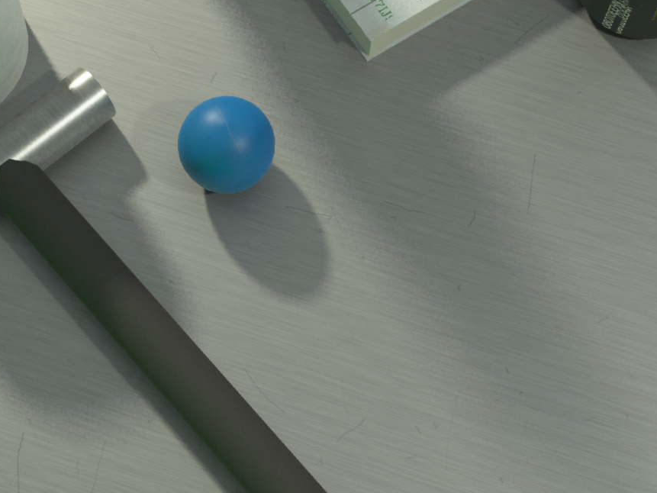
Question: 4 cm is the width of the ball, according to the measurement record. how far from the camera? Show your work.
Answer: Real size = 4.0 cm (given)
Opposite edges: (178, 145), (274, 145)
Size in pixels = 274 - 178 = 96 px
Focal length ~ 1680 px
Distance = focal length * real size / size in pixels = 1680 * 4.0 / 96 = 70.0 cm
